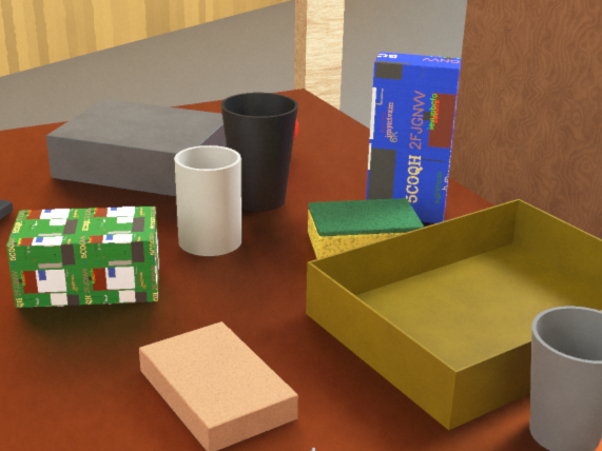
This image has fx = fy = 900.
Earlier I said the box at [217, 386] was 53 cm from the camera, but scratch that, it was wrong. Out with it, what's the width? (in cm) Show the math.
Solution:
Depth ≈ 68.7 cm
Edge pixels: (178, 416), (254, 353)
Span in the image = √((254 − 178)² + (416 − 353)²) = 99 px
Physical span = depth × span in the image / focal length = 68.7 × 99 / 900 = 7.6 cm
